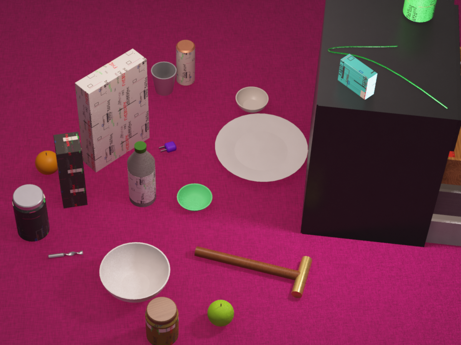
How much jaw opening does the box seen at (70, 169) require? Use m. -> approx. 0.06 m
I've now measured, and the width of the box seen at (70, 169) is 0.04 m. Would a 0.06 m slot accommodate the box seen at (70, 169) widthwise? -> yep
